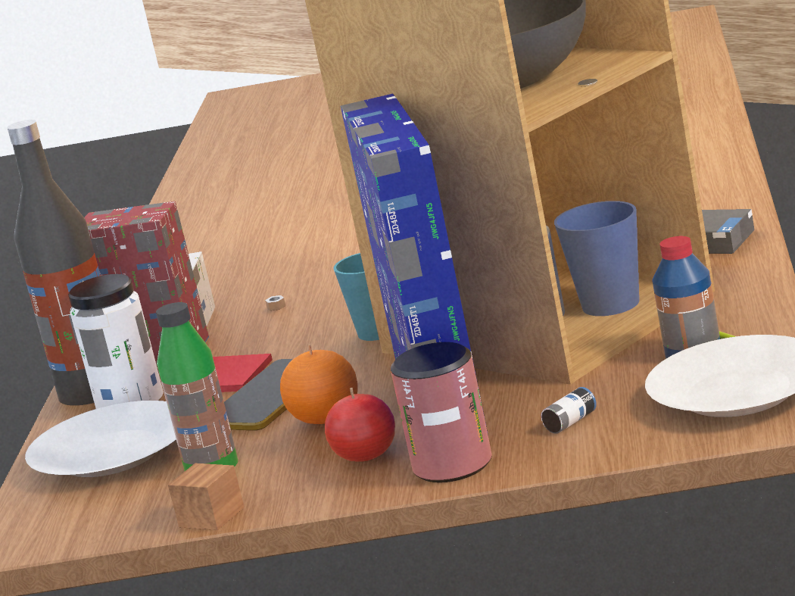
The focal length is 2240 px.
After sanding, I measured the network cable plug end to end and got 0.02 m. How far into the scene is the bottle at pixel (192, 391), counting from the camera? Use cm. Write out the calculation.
Actual size ≈ 15.8 cm
Edges: (170, 304), (210, 463)
Apparent size = √((210 − 170)² + (463 − 304)²) = 164 px
Distance from the camera = focal length × actual size / apparent size = 2240 × 15.8 / 164 = 215.8 cm
